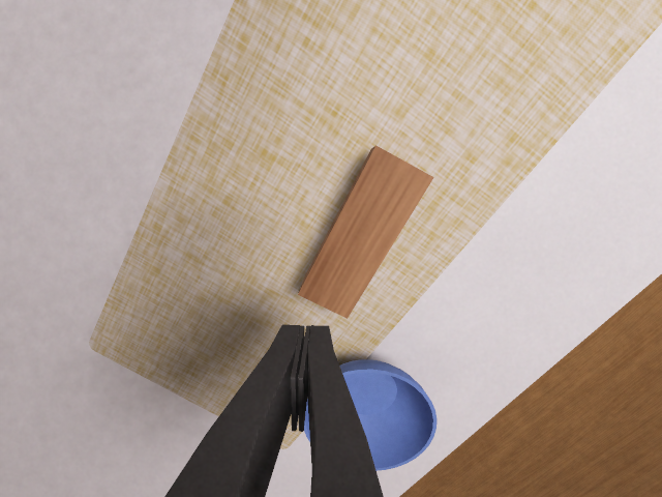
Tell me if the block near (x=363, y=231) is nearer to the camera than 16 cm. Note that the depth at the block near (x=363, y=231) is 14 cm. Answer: yes
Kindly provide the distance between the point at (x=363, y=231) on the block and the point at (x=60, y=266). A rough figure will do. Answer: approx. 22 cm
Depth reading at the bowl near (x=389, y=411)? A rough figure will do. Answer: approx. 20 cm
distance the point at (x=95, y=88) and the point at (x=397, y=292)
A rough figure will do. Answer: approx. 22 cm
